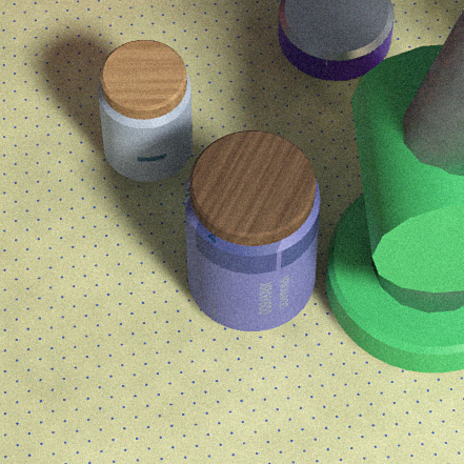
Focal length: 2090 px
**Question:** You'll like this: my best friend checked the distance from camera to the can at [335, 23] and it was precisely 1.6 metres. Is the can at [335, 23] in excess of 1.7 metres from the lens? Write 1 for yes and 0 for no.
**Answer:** 0

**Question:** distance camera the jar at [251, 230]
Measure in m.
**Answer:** Approx. 1.4 metres.

